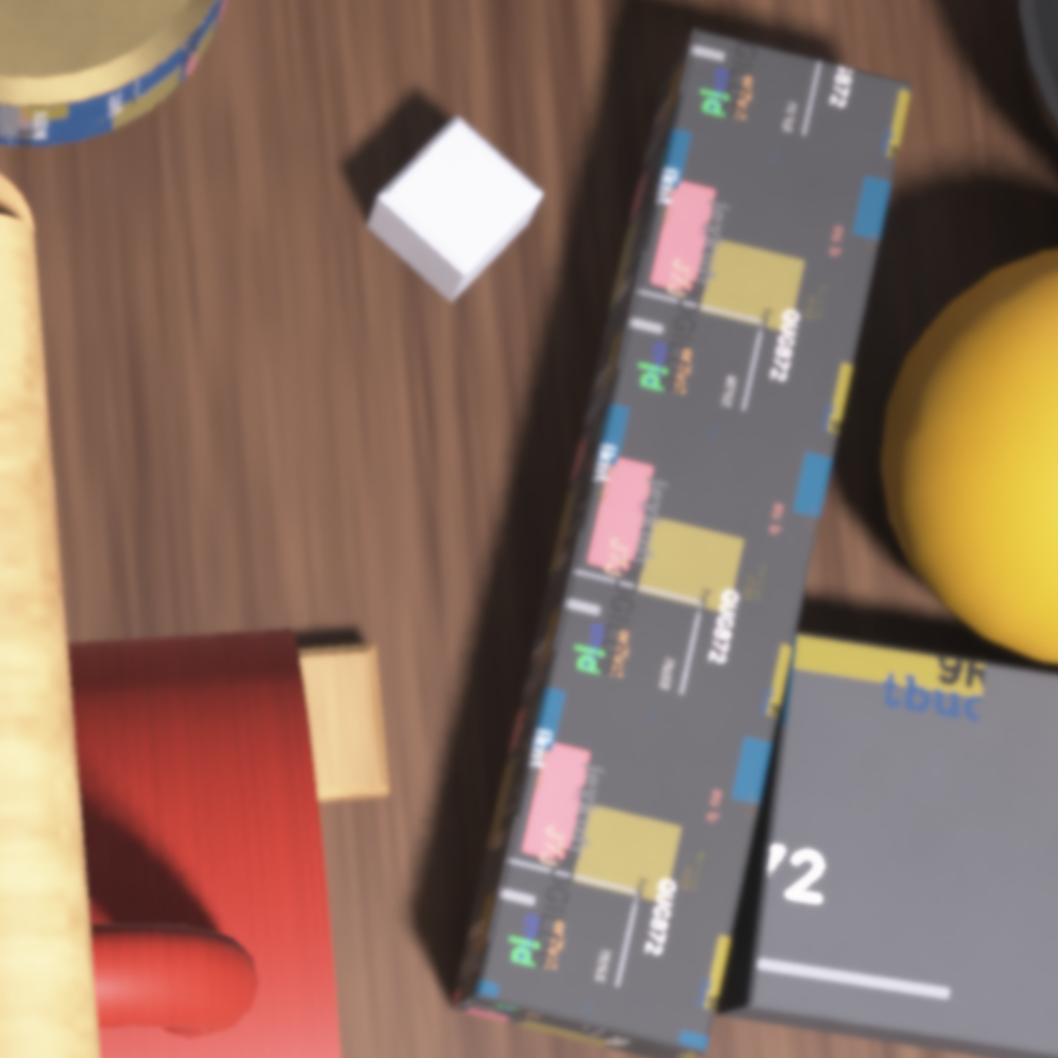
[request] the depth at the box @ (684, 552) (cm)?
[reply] 64.8 centimeters
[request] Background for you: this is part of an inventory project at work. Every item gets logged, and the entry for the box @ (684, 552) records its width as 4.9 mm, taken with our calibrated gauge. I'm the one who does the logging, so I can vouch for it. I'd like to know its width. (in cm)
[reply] About 4.9 centimeters, going by the photo. Is 4.9 mm a typo?
